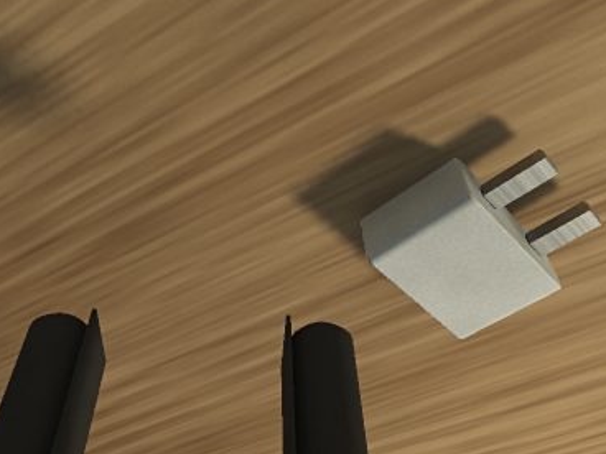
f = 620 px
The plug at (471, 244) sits 0.159 m from the camera.
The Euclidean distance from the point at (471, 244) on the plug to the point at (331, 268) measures 0.046 m.
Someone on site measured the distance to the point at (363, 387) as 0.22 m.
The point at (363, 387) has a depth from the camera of 0.22 m.
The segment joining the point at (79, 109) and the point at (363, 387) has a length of 0.134 m.
